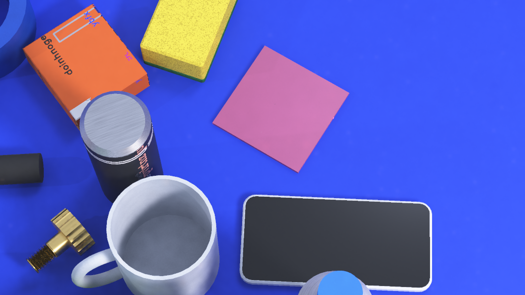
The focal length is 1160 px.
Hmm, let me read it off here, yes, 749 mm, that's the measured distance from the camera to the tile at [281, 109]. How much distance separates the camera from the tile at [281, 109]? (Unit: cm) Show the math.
Distance ≈ 74.9 cm (from the question)
There's nothing to calculate: the depth is 74.9 cm.
